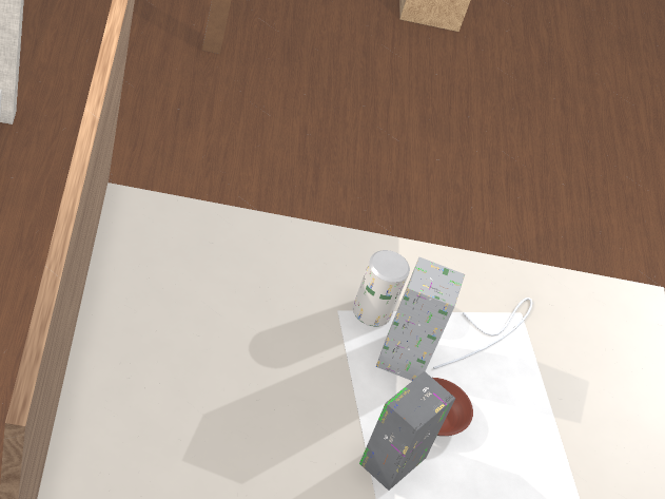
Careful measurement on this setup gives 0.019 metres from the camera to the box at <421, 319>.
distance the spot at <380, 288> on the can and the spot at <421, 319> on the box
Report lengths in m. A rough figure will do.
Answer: ~0.1 metres
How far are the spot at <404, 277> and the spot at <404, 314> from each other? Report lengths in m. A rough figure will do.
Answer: ~0.1 metres
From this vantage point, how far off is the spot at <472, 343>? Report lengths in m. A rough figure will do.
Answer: ~2.2 metres
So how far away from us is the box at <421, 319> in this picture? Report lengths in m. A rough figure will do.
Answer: 0.019 metres can't be right. It looks like about 2 metres.
